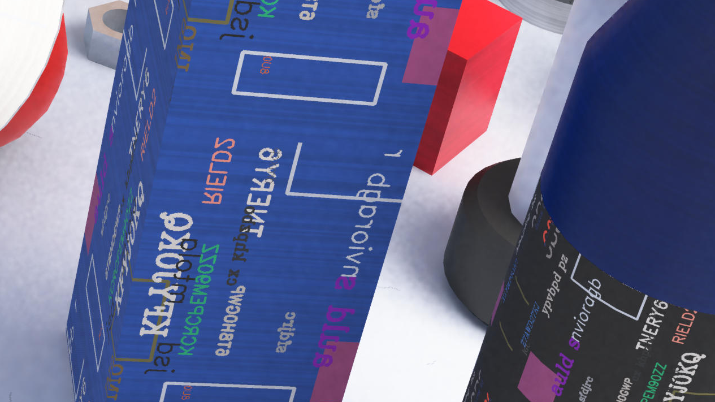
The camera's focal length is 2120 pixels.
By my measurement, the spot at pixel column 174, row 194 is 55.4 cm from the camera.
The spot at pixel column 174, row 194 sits 55.4 cm from the camera.
